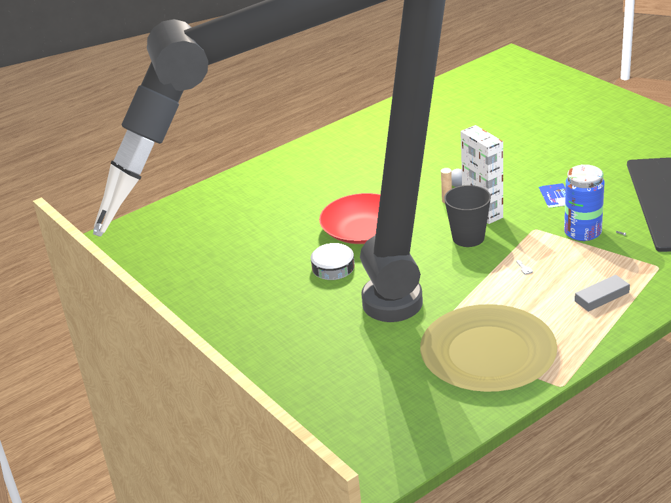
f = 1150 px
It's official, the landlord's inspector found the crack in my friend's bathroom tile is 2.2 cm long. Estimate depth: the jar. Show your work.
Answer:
Actual span: about 7.3 cm
Edges: (565, 202), (603, 203)
Span in the image = sqrt((603 - 565)^2 + (203 - 202)^2) = 38 px
Depth = focal length * actual span / span in the image = 1150 * 7.3 / 38 = 220.9 cm
